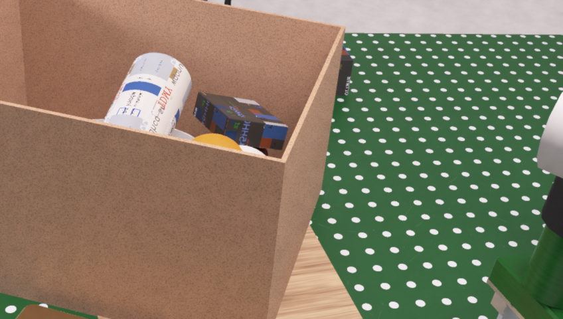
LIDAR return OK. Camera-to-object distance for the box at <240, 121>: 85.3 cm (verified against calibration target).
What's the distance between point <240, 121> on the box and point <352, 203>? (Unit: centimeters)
22.3
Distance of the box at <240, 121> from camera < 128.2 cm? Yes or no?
Yes.
